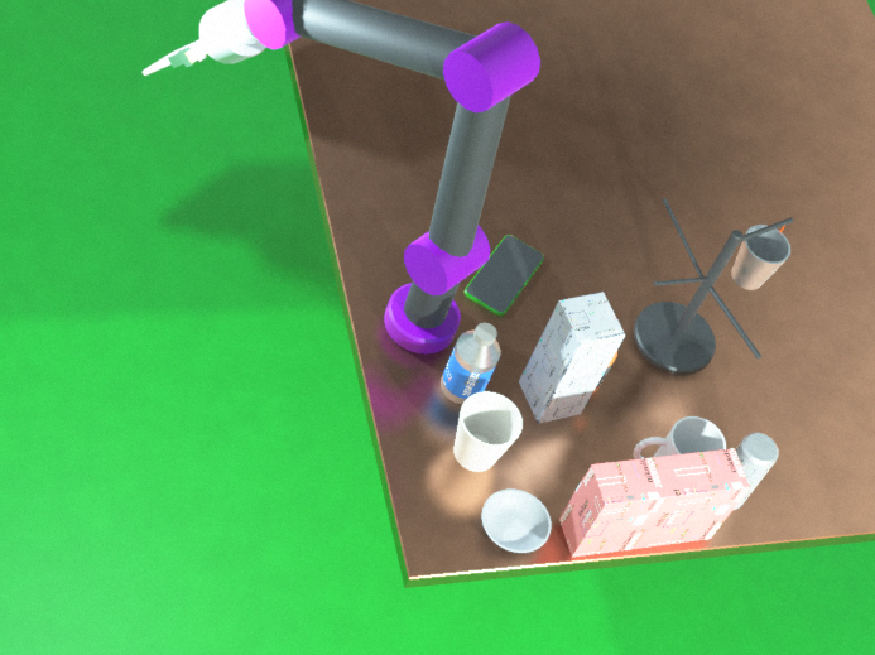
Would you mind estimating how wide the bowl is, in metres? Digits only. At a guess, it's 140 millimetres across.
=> 0.1
